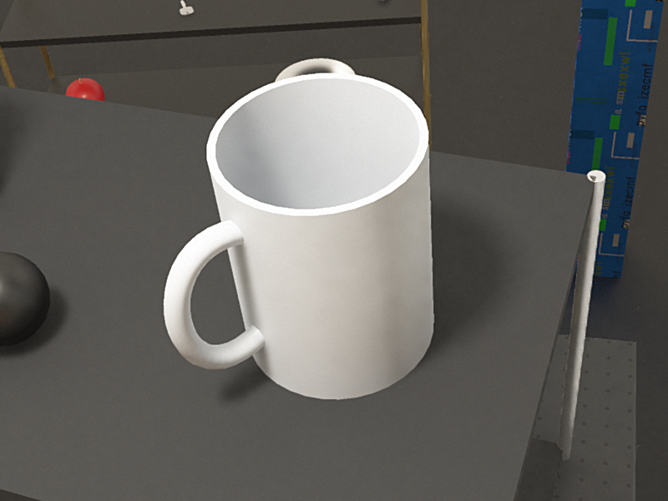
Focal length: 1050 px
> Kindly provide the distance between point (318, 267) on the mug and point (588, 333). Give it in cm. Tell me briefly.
Around 166.5 cm, point to point.
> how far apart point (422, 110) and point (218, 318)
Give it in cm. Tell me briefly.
Approximately 138.7 cm.
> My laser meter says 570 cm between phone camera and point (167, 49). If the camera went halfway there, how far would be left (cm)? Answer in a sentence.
Going by the figure you gave, it's 285 cm.
